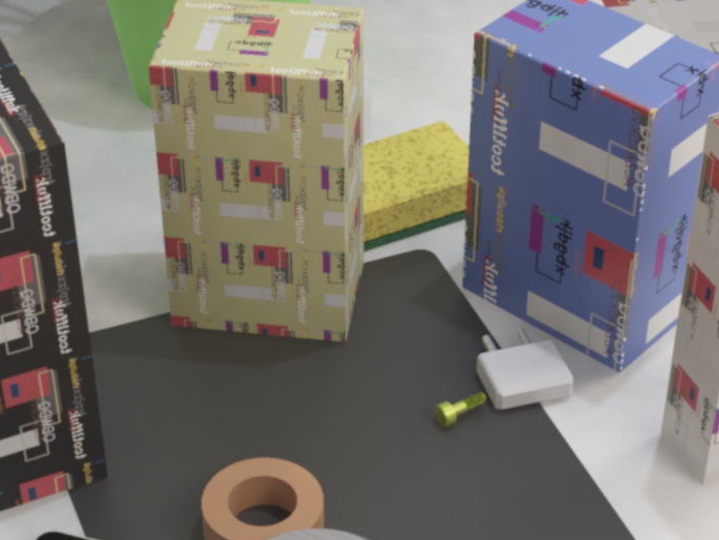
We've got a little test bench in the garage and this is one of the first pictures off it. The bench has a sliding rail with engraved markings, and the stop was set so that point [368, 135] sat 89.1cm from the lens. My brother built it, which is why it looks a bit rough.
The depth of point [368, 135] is 89.1cm.
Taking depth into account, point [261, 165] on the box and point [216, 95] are 3.5cm apart.
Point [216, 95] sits 70.2cm from the camera.
